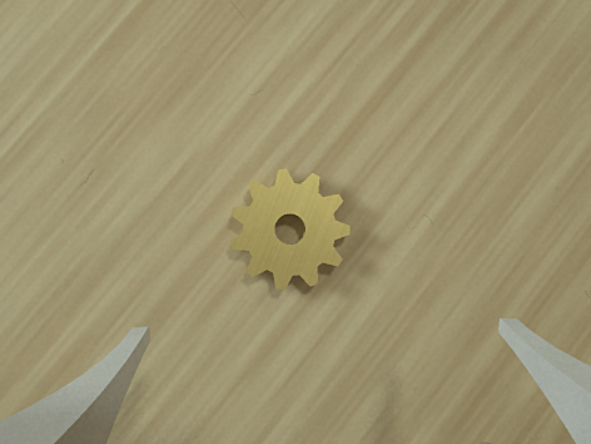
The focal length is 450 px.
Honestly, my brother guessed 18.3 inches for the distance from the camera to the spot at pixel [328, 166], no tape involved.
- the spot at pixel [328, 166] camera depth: 7.8 inches
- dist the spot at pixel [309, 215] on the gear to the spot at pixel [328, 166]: 1 inch
